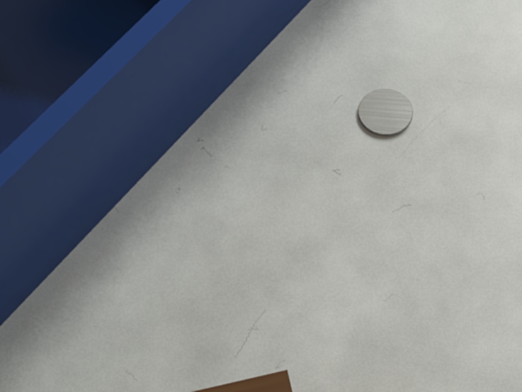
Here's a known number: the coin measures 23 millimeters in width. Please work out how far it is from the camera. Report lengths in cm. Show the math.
Real span ≈ 2.3 cm (your figure)
Edges: (358, 112), (412, 112)
Span in the image = 412 - 358 = 54 px
Focal length ≈ 1260 px
Depth = focal length × real span / span in the image = 1260 × 2.3 / 54 = 53.7 cm
